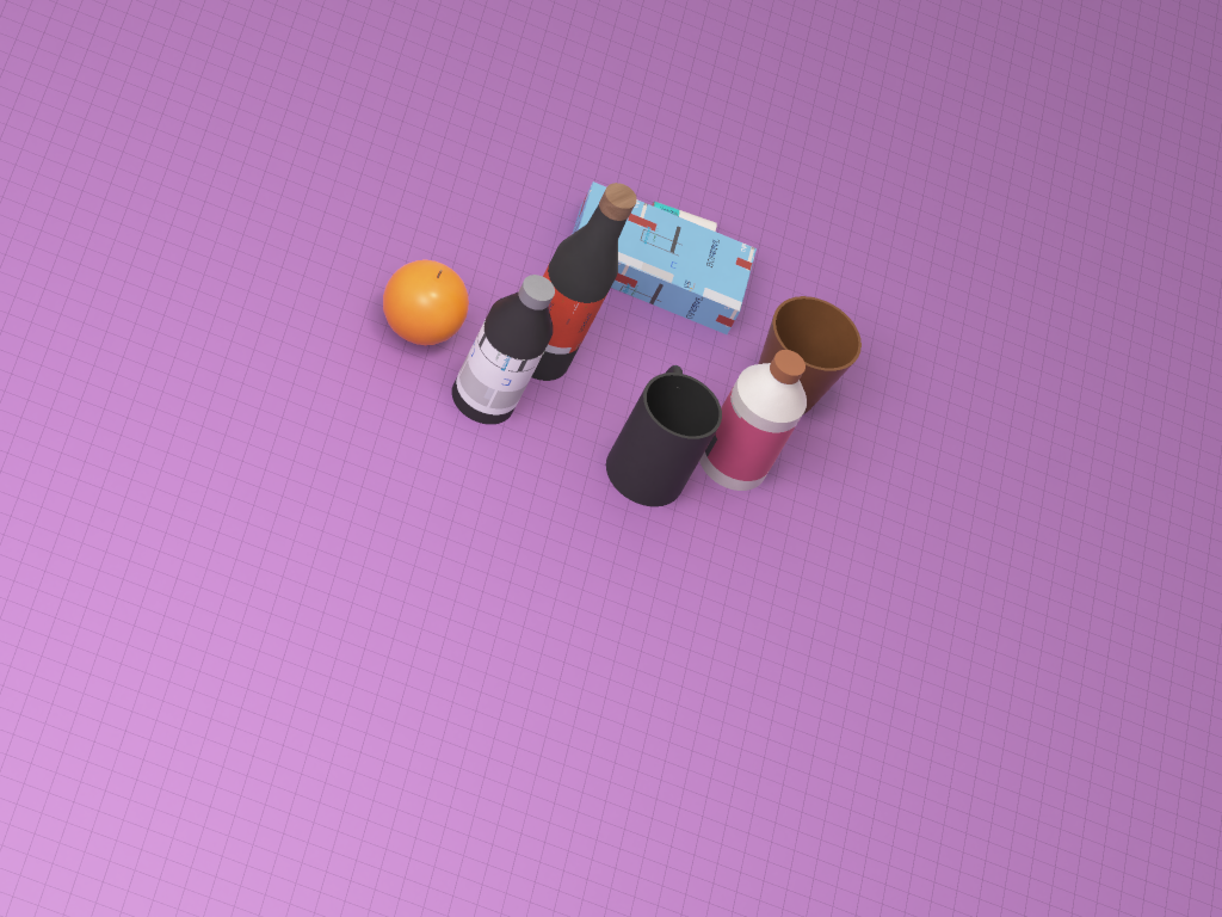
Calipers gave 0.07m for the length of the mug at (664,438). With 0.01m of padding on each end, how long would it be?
0.09m
